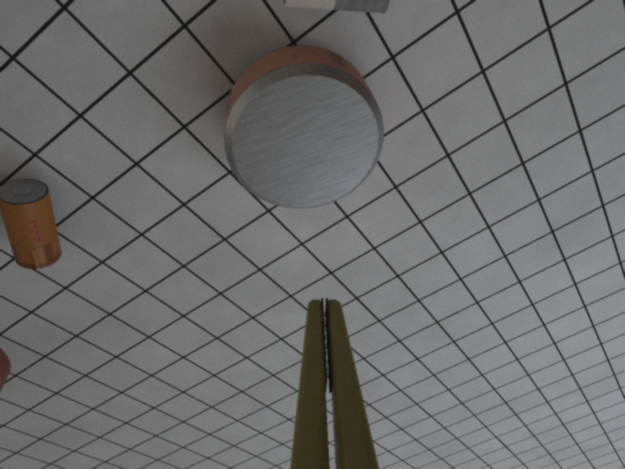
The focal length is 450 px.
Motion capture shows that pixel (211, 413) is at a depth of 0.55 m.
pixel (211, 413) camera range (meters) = 0.55
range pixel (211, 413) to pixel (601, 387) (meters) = 0.53
